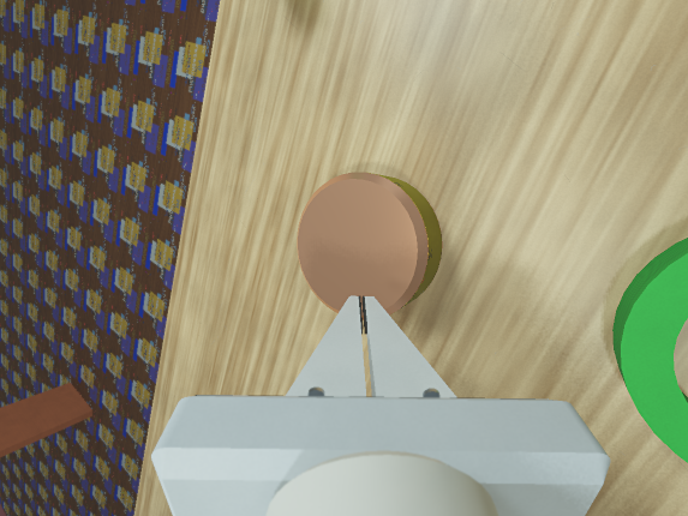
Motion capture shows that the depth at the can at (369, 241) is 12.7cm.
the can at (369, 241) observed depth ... 12.7cm
